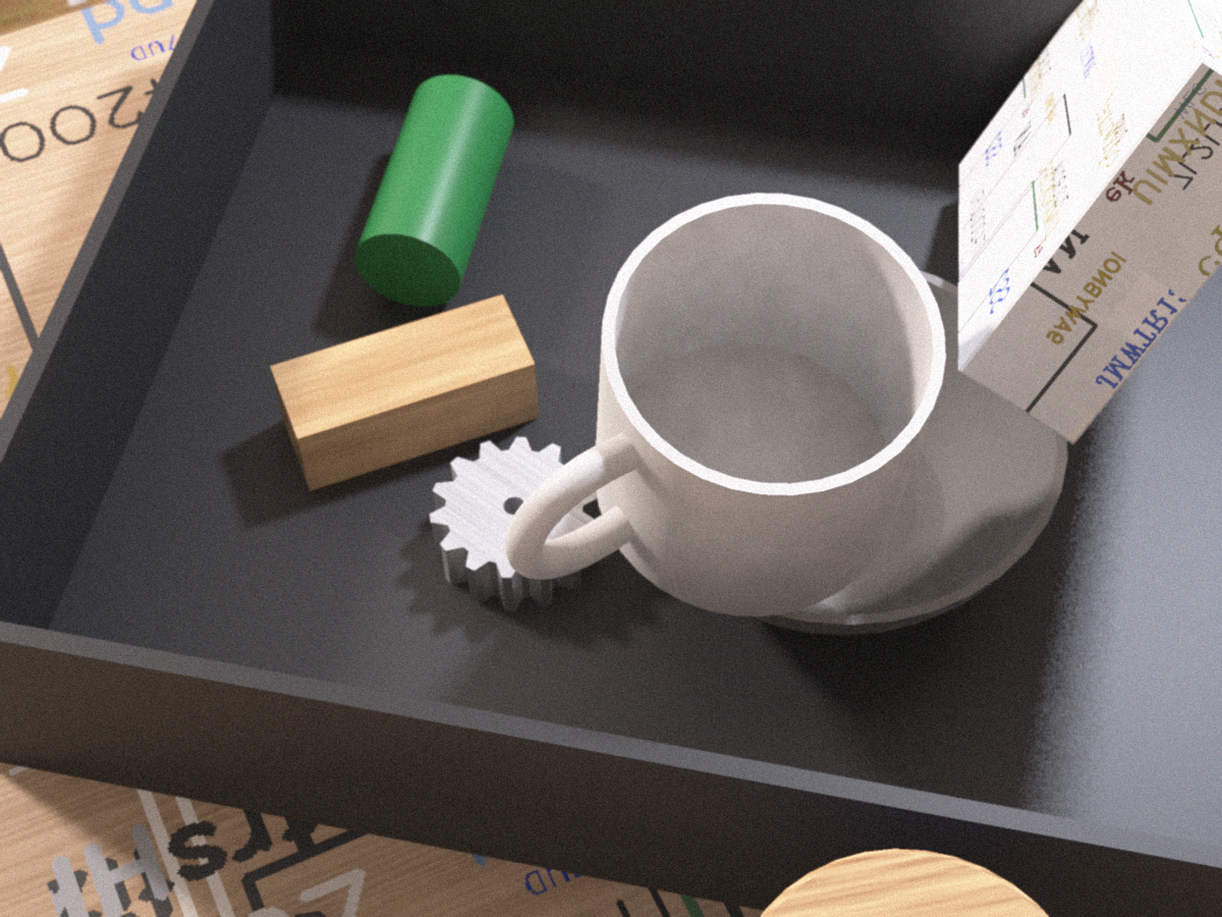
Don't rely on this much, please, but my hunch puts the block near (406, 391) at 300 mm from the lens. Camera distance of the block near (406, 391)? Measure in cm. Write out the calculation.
True size ≈ 7.7 cm
Opposite edges: (287, 429), (529, 352)
Size in pixels = √((529 - 287)² + (429 - 352)²) = 254 px
Focal length ≈ 2210 px
Distance from the camera = focal length × true size / size in pixels = 2210 × 7.7 / 254 = 67.0 cm
